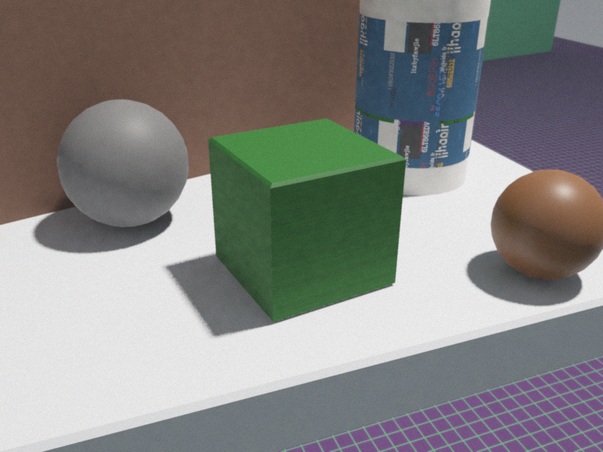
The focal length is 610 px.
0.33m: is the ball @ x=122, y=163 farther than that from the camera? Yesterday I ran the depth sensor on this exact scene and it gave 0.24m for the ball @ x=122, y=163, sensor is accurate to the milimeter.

nope

